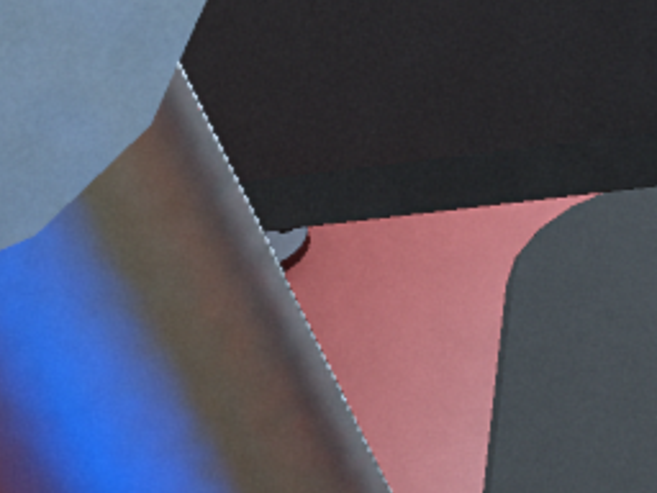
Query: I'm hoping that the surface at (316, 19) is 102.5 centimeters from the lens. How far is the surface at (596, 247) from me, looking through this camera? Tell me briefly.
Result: In camera coordinates, the surface at (596, 247) has a depth of 78.2 centimeters.
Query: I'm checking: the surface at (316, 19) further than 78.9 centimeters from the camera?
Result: nope
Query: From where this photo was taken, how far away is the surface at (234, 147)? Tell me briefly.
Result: The camera sees the surface at (234, 147) at a depth of 68.8 centimeters.
